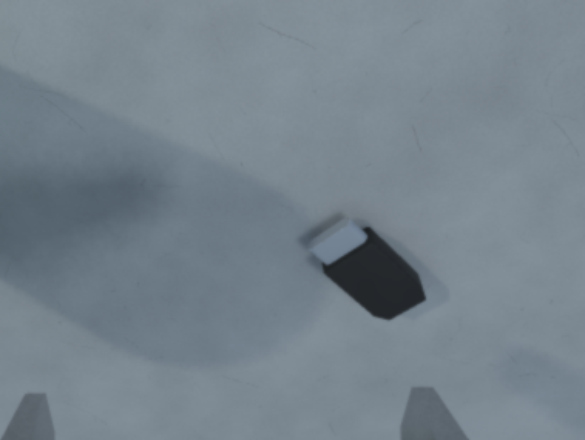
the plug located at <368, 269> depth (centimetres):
24
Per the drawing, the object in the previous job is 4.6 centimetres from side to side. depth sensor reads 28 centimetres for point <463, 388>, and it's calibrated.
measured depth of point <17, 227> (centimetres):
21.1
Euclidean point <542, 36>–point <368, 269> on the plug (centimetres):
8.1
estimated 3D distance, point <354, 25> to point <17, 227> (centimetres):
11.8
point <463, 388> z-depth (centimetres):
28
